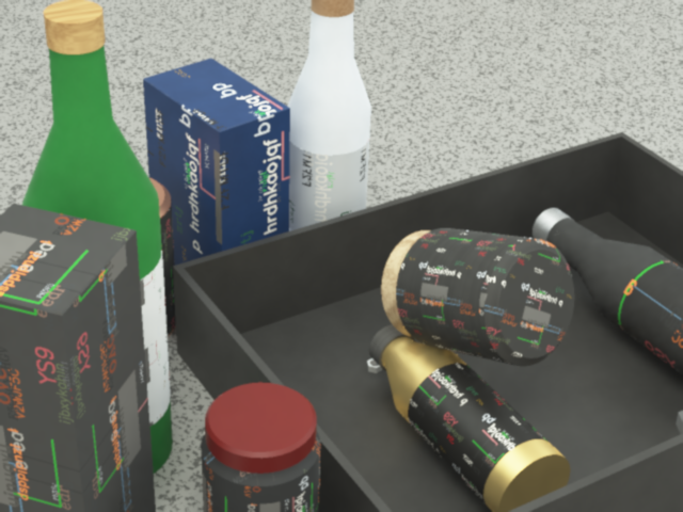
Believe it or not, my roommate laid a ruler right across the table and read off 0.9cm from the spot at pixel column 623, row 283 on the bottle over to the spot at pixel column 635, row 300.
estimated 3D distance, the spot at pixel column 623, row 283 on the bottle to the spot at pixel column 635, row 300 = 0.9cm
